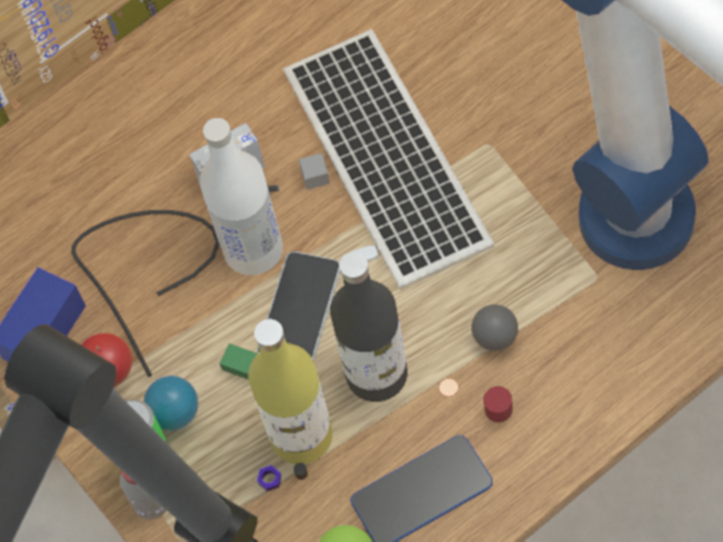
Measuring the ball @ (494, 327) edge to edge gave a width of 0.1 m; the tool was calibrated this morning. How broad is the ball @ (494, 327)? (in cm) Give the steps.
Real span = 10.0 cm, as given
Answer: 10.0 cm
